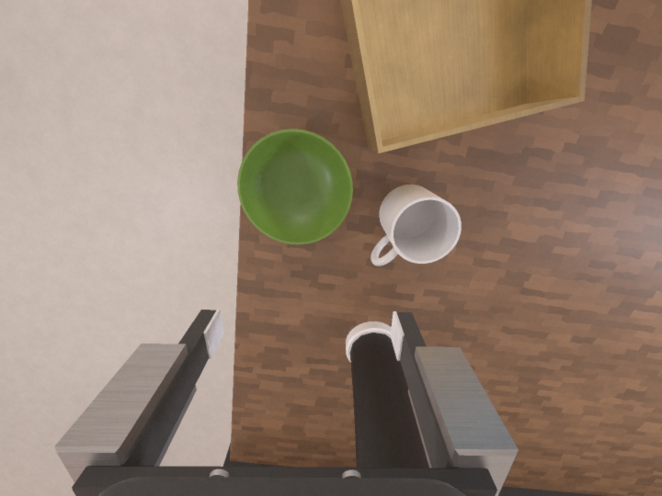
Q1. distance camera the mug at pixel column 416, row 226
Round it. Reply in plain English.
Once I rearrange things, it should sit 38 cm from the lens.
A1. That's 41 cm.

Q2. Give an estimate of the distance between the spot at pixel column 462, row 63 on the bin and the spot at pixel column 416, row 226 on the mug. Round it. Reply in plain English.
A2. Looks like 20 cm.

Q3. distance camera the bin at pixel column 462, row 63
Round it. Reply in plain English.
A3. Estimated at 34 cm.

